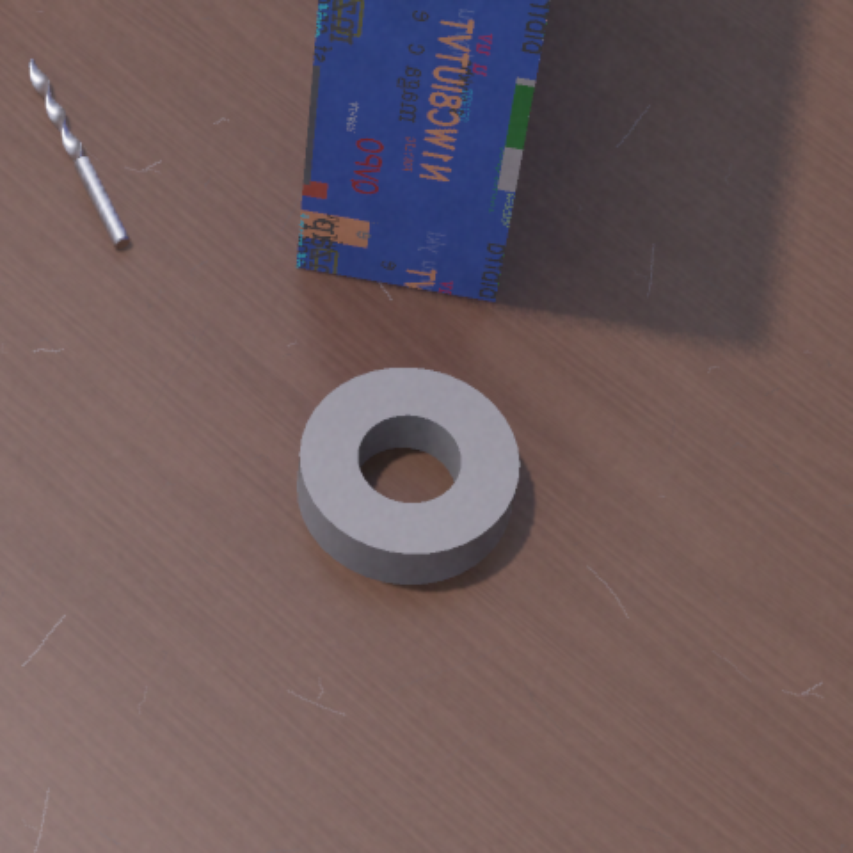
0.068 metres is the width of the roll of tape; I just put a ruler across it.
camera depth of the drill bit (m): 1.013
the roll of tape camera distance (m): 0.922
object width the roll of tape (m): 0.068
